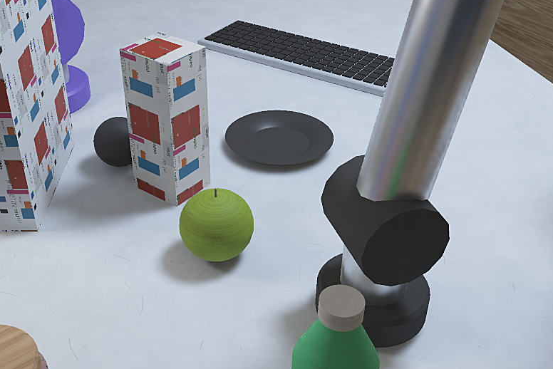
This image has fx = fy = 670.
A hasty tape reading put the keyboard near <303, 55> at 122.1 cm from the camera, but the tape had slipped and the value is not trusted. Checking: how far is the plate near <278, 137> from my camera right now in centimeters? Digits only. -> 95.8
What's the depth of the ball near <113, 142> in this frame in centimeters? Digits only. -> 84.8
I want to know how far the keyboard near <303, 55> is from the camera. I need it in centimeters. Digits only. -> 117
